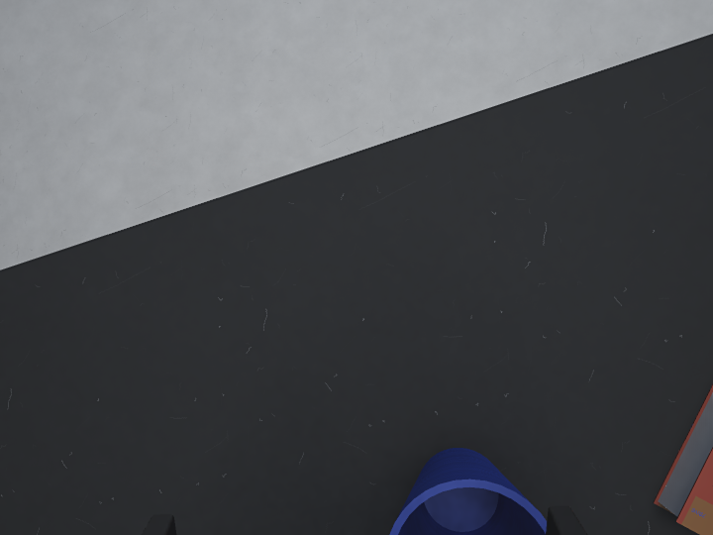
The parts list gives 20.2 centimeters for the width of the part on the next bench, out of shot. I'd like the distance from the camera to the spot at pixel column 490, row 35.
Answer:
~110.2 centimeters.
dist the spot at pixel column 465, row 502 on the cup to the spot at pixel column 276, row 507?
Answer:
~10.9 centimeters.
